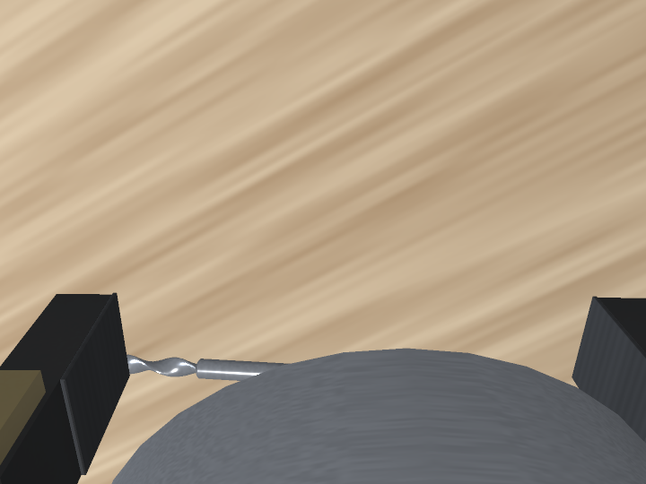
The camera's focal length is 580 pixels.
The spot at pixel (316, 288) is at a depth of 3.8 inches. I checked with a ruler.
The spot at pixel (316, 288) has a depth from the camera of 3.8 inches.
